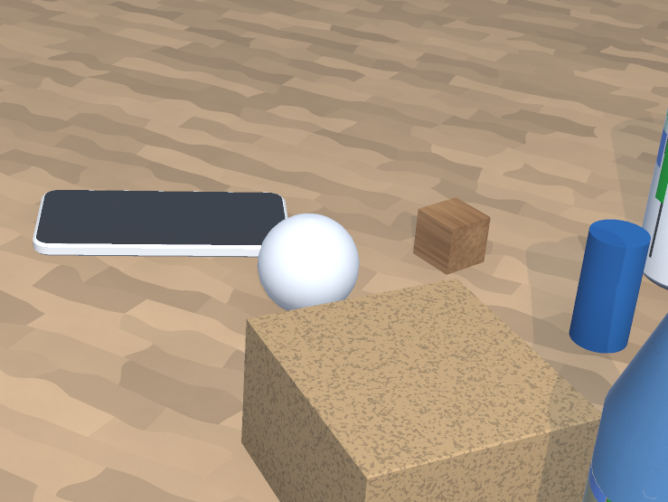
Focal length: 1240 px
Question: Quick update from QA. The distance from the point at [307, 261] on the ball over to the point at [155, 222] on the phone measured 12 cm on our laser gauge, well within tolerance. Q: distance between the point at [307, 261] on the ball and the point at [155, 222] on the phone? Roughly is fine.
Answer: 12 cm.

